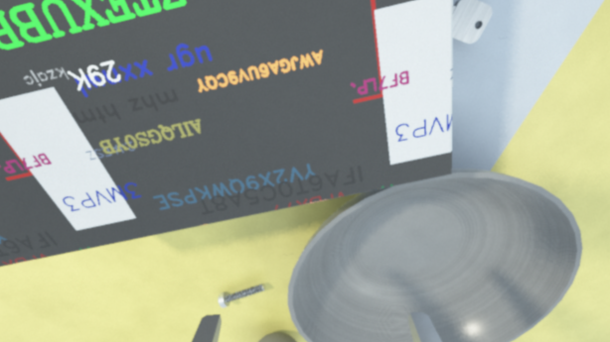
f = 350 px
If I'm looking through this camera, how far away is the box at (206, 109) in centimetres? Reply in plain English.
Relative to the camera, the box at (206, 109) sits at a depth of 11.9 cm.
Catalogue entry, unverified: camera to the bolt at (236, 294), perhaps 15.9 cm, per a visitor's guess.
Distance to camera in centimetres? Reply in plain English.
The depth of the bolt at (236, 294) is 27 cm.
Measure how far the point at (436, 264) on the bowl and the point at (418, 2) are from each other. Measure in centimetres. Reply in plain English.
Straight-line distance, the point at (436, 264) on the bowl to the point at (418, 2): 21.3 cm.
